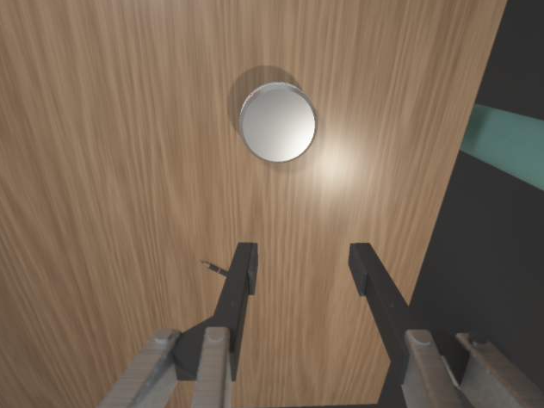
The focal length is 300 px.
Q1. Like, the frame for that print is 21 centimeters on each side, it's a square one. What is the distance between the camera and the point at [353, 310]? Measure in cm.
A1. 50.4 centimeters

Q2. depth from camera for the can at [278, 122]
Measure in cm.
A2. 32.2 centimeters

